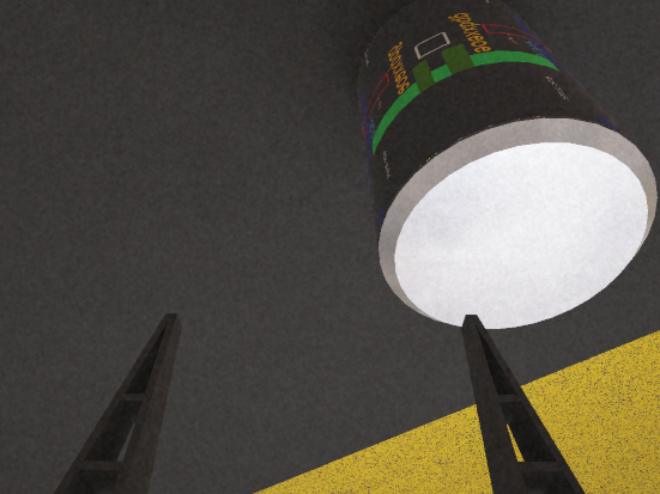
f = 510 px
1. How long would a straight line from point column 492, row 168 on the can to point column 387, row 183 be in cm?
3 cm
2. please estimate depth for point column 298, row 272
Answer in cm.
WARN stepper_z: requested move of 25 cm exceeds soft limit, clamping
30 cm
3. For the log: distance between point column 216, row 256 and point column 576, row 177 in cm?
20 cm
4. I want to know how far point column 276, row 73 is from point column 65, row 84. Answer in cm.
9 cm
